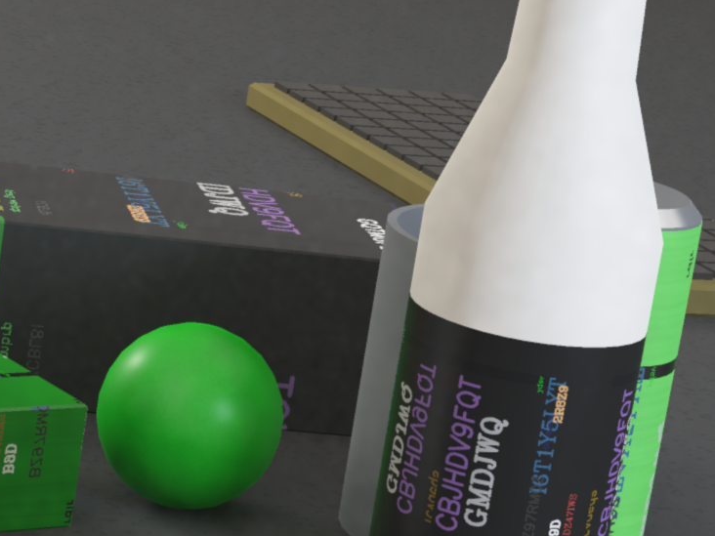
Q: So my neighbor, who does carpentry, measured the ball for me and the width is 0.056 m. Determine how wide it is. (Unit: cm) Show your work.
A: True size = 5.6 cm (given)
So the width is 5.6 cm.
